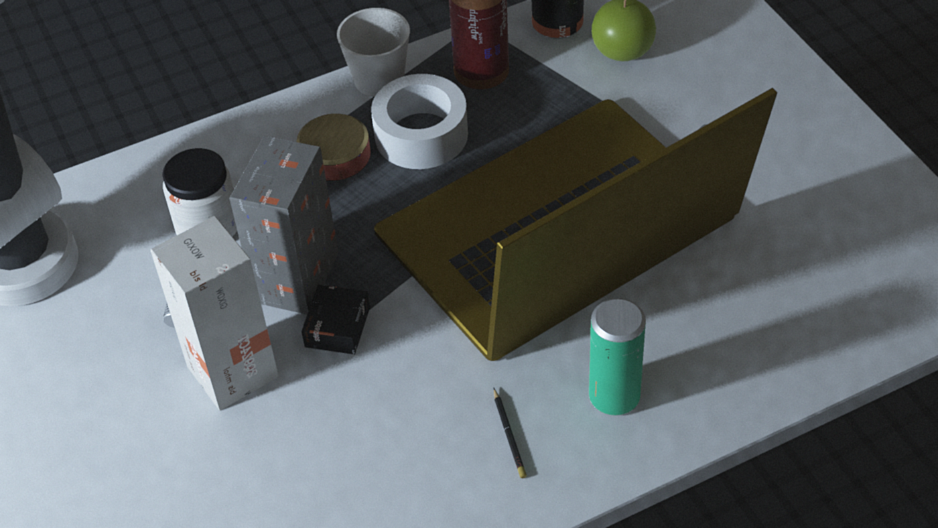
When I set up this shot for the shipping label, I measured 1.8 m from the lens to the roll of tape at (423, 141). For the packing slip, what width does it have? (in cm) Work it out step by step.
Depth ≈ 180.0 cm (as stated)
Endpoints: (373, 125), (466, 117)
Apparent size = √((466 − 373)² + (125 − 117)²) = 93 px
Focal length ≈ 1520 px
Real size = depth × apparent size ÷ focal length = 180.0 × 93 ÷ 1520 = 11.0 cm
